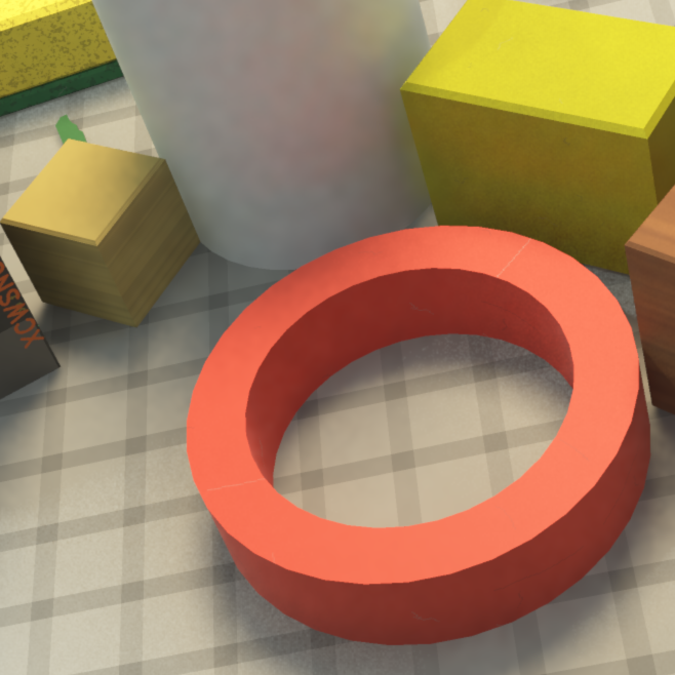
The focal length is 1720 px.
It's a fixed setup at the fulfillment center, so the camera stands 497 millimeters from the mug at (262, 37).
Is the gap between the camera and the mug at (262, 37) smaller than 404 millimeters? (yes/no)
no
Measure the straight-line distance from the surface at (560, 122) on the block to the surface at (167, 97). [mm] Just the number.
120
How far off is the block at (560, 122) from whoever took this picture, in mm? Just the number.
491
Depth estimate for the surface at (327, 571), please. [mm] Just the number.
444
